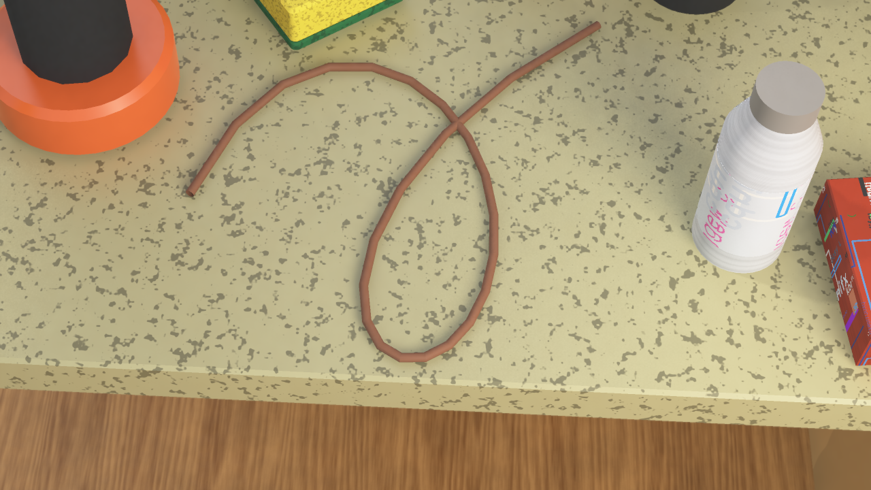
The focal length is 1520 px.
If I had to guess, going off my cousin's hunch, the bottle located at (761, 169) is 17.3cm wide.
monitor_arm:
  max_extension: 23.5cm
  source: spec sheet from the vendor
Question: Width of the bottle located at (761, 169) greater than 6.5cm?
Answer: no

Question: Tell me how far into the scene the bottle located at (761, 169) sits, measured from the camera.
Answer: approx. 67cm

